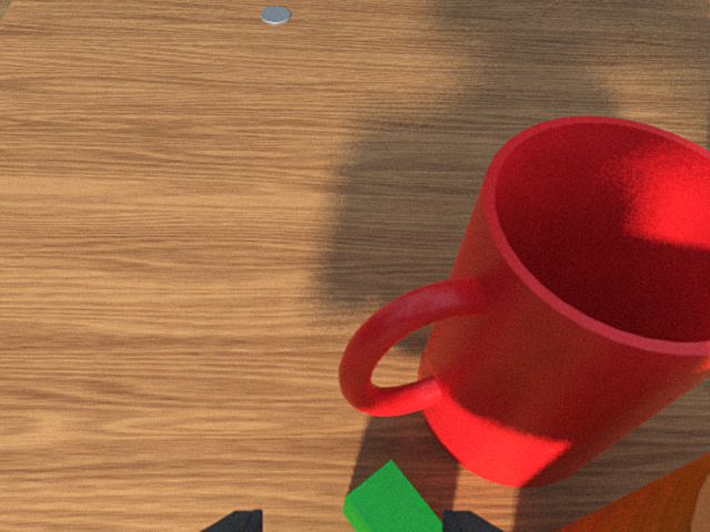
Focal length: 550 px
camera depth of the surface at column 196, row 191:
28.1 centimeters.
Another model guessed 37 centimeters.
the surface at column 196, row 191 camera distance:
28.1 centimeters.
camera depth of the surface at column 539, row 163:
16.5 centimeters.
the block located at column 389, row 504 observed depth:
17.5 centimeters.
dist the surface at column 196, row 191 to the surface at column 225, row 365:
10 centimeters.
